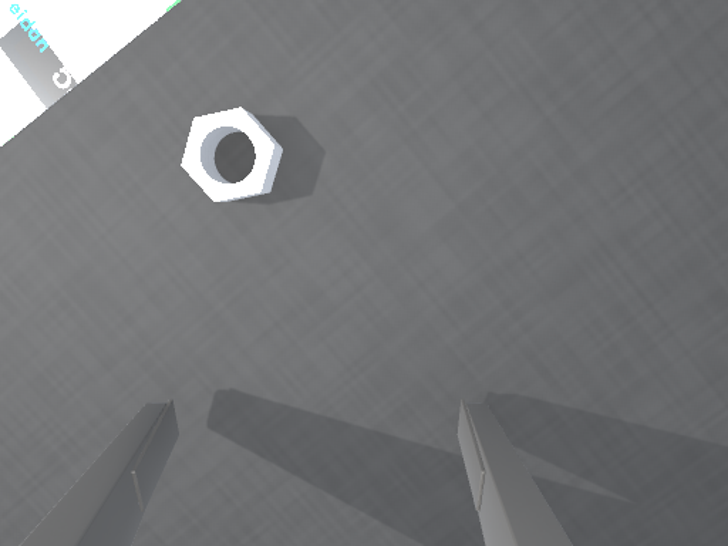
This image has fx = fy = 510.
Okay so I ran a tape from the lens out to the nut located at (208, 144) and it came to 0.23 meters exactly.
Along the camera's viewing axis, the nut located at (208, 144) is 0.23 meters out.
